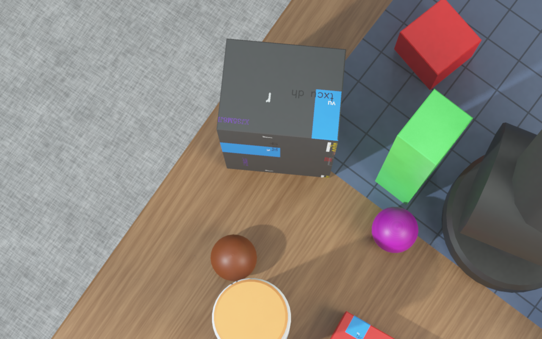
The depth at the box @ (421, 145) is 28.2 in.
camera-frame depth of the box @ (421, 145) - 28.2 in.
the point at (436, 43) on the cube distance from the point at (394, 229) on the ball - 6.2 in.
